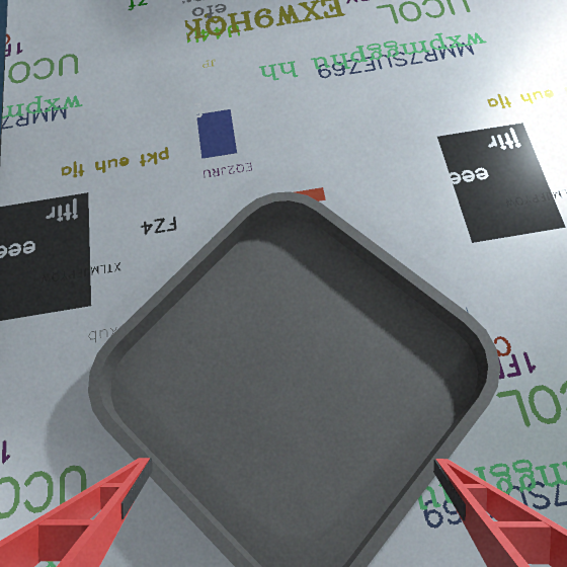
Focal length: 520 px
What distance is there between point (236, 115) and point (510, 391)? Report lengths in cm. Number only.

28.2

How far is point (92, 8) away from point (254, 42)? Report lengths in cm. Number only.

15.1

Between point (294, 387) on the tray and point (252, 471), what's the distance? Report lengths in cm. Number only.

5.6

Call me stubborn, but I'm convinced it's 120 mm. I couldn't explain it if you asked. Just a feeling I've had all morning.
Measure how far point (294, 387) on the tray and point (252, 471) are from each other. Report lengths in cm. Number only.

5.6

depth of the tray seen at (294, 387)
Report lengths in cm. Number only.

32.8

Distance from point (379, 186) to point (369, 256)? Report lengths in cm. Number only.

6.6

